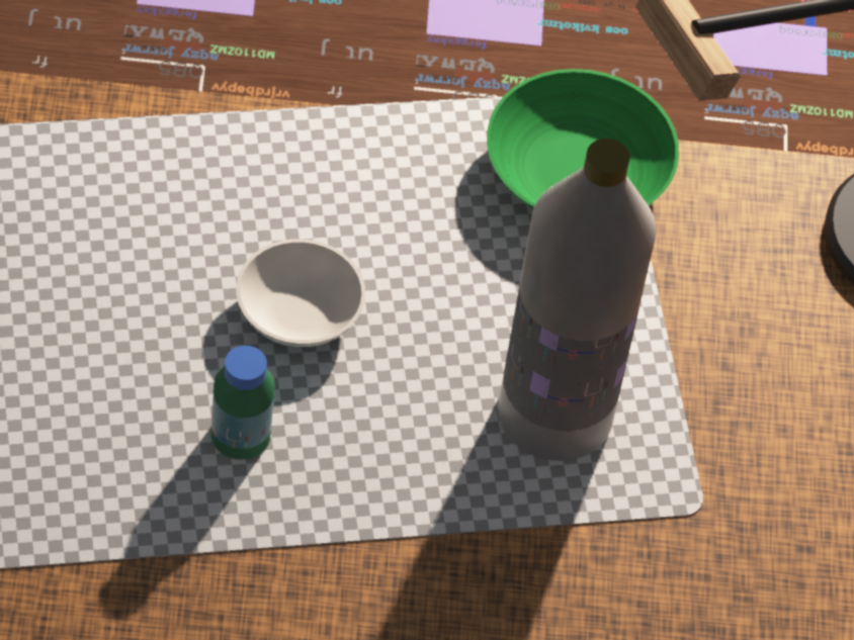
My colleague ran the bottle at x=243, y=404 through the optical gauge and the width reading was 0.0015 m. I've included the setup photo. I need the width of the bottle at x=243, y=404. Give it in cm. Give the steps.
0.0015 m can't be right, so I'll go by the picture.
Distance from the camera ≈ 246.8 cm
Endpoints: (213, 400), (272, 404)
Span in the image = √((272 - 213)² + (404 - 400)²) = 59 px
Focal length ≈ 3410 px
True span = distance from the camera · span in the image / focal length = 246.8 · 59 / 3410 = 4.3 cm
